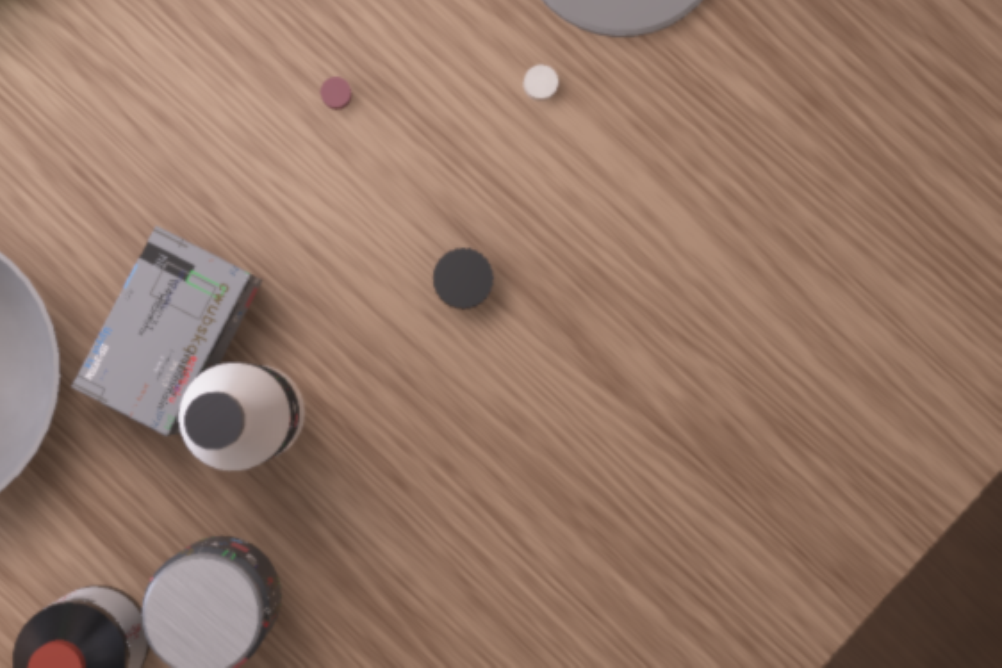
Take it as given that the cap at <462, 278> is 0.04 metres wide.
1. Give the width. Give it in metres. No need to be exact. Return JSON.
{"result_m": 0.04}
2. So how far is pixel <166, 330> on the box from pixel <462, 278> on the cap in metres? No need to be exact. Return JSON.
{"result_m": 0.2}
